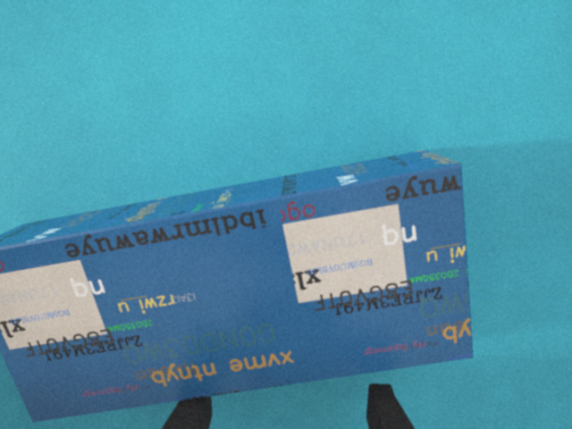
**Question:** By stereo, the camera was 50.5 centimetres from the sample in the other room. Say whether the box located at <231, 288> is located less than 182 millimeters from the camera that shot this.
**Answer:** yes

